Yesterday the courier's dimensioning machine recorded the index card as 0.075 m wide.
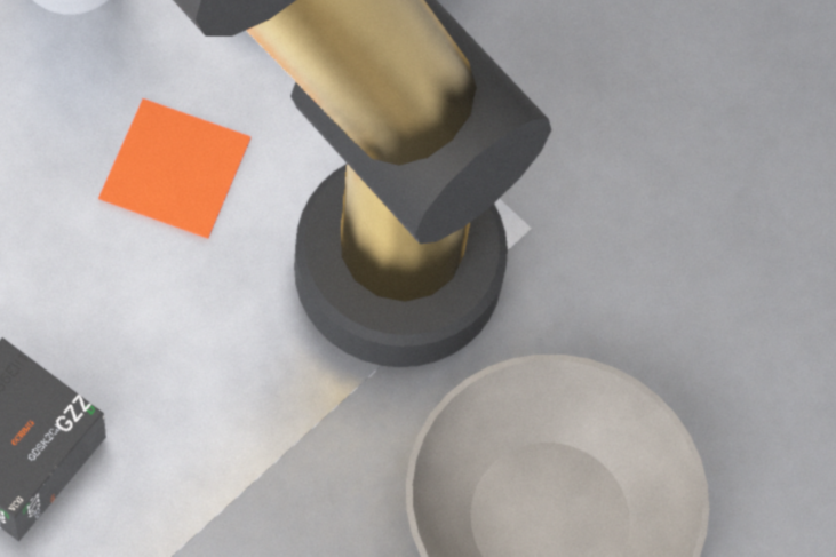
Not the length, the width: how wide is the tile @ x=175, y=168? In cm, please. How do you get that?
Distance from the camera ≈ 143.9 cm
Opposite edges: (120, 147), (229, 187)
Span in pixels = √((229 − 120)² + (187 − 147)²) = 116 px
Focal length ≈ 3020 px
Actual span = distance from the camera × span in pixels / focal length = 143.9 × 116 / 3020 = 5.5 cm
